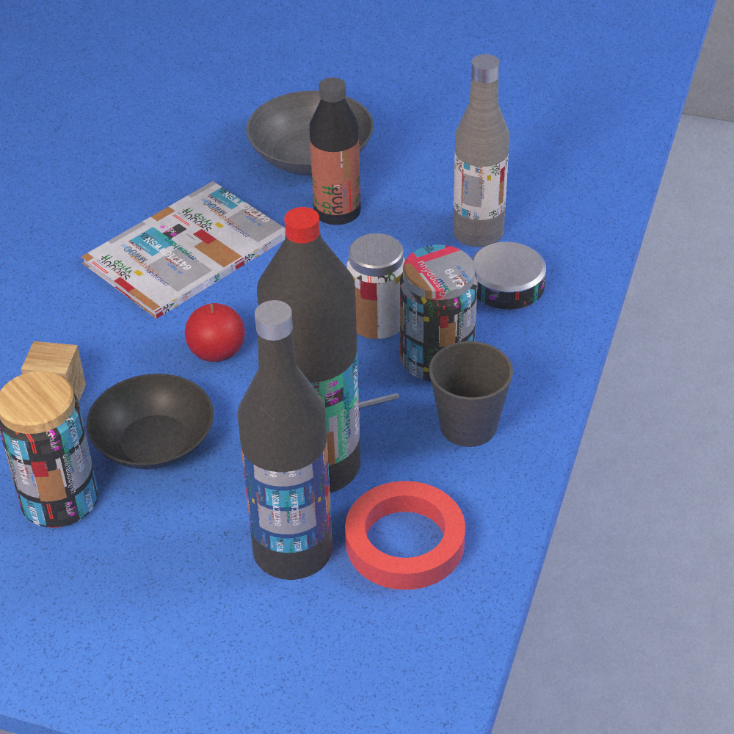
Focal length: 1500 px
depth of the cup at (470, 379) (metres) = 1.53
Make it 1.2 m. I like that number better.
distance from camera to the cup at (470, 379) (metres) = 1.53
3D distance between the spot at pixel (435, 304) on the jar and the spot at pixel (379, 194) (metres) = 0.35
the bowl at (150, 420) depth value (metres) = 1.54
